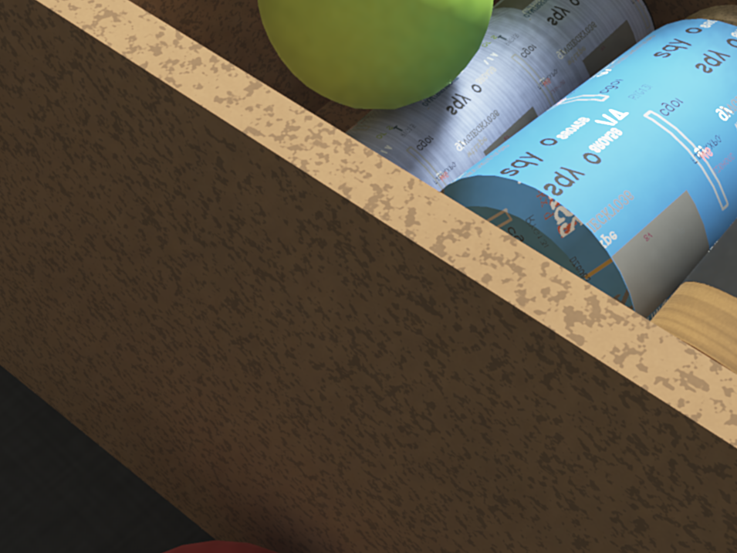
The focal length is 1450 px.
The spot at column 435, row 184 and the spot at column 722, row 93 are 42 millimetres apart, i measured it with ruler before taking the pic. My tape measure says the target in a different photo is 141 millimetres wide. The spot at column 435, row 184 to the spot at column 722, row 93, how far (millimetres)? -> 42 millimetres
